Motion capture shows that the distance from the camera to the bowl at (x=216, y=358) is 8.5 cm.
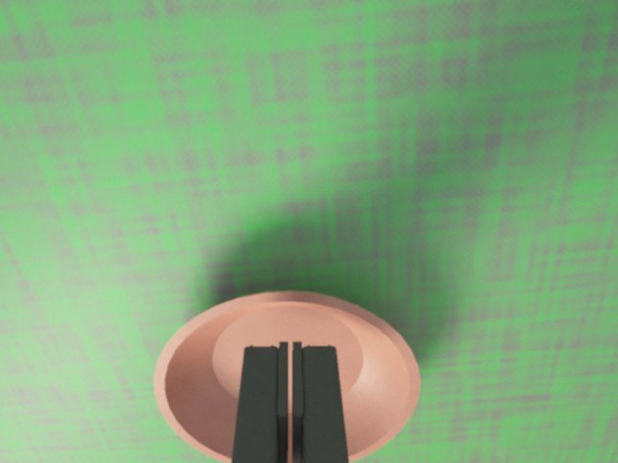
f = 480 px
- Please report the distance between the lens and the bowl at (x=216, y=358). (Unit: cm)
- 8.5 cm
